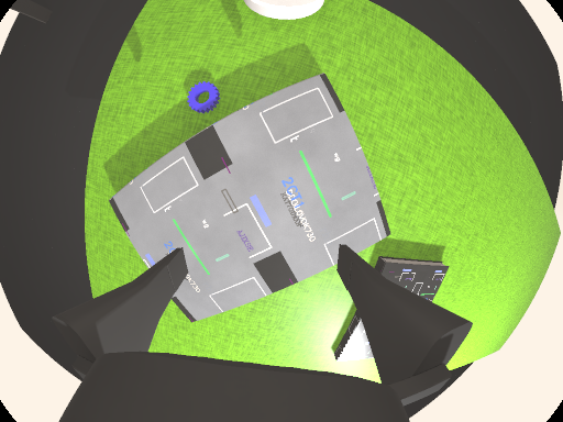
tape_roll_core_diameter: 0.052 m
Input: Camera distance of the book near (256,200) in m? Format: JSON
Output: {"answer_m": 0.177}
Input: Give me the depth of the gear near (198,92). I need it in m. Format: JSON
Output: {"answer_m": 0.163}
